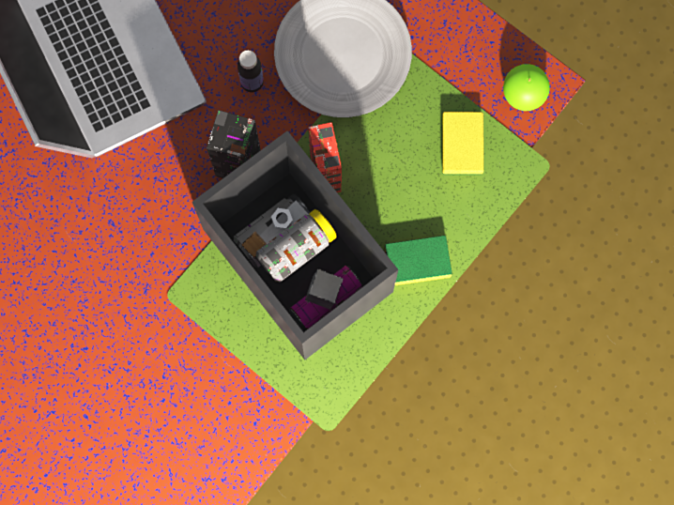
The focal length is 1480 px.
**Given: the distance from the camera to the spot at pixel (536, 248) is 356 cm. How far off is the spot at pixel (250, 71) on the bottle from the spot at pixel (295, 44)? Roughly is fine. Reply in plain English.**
I get 15 cm.

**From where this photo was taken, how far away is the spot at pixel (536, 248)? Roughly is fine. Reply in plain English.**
The camera is 356 cm from the spot at pixel (536, 248).

